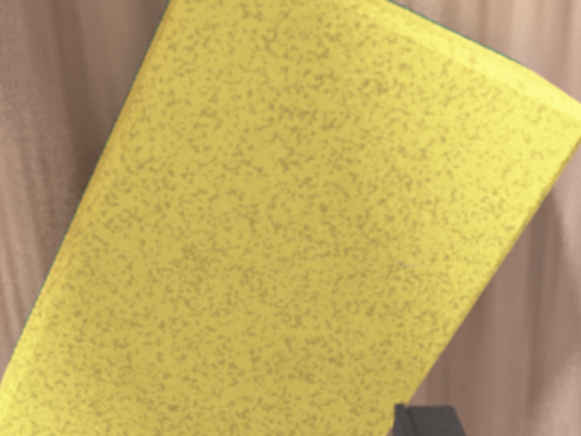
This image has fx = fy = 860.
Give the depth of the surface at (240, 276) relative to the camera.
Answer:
around 0.149 meters
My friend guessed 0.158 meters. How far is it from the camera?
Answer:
around 0.149 meters
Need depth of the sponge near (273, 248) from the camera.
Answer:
around 0.148 meters
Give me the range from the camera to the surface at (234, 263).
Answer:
around 0.148 meters
